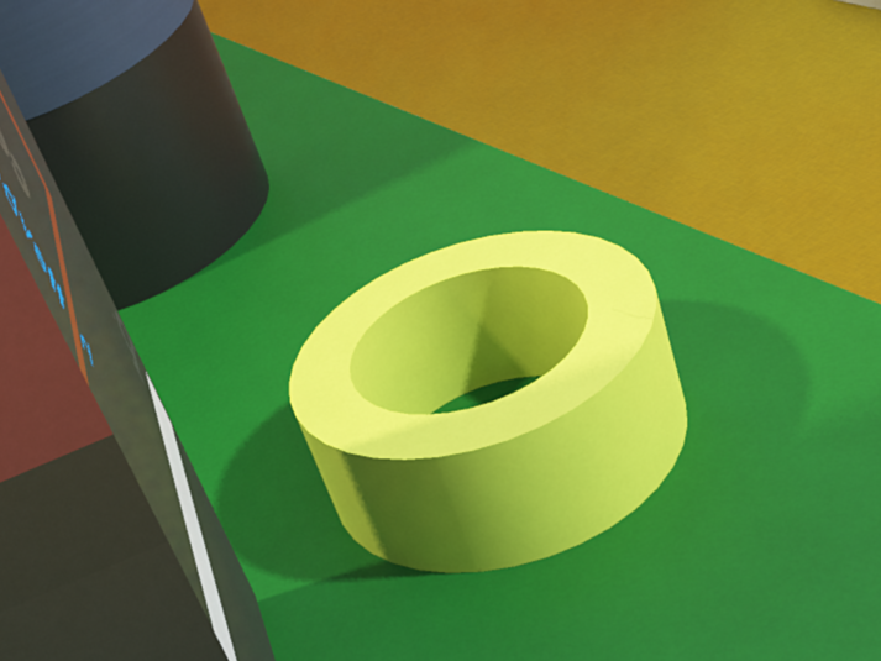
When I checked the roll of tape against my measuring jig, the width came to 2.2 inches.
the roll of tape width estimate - 2.2 inches
